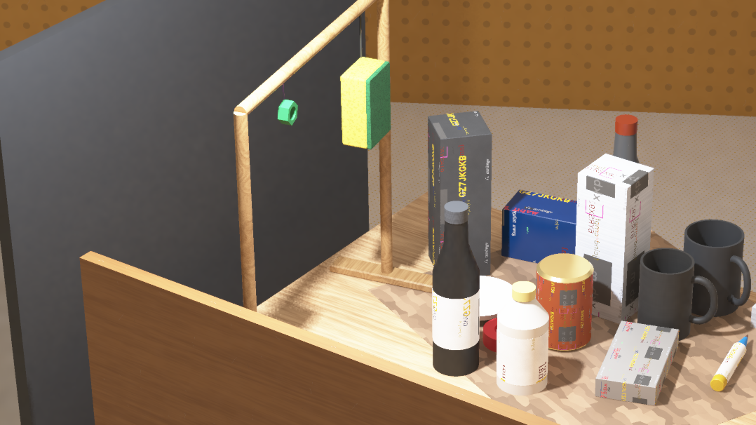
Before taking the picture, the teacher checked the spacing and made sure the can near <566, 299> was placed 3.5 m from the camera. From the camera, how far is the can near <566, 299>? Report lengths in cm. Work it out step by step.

Distance from the camera ≈ 350.0 cm (from the question)
No estimate is needed, so the answer is 350.0 cm.
